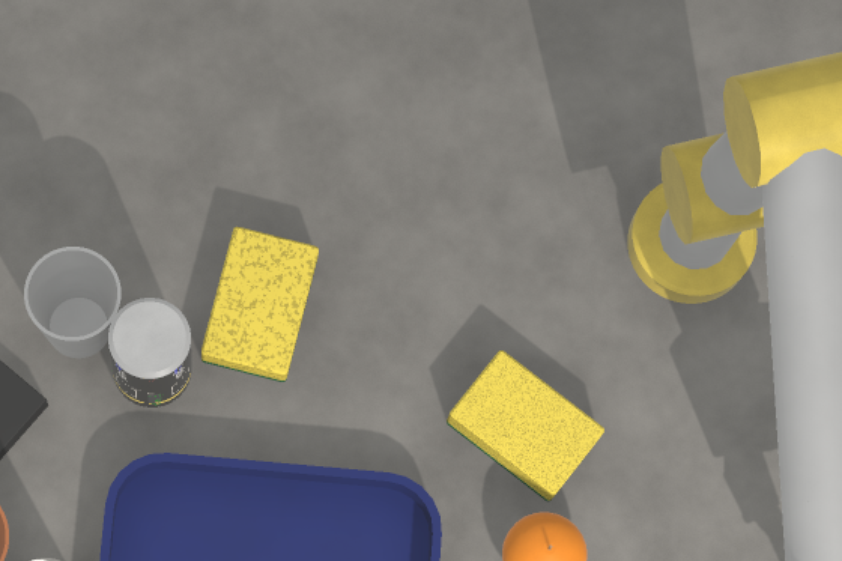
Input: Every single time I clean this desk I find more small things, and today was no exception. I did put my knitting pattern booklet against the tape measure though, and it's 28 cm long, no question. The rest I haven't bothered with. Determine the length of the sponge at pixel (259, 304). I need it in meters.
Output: 0.12 meters
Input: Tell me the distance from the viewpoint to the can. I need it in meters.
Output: 2.16 meters
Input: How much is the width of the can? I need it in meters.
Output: 0.06 meters
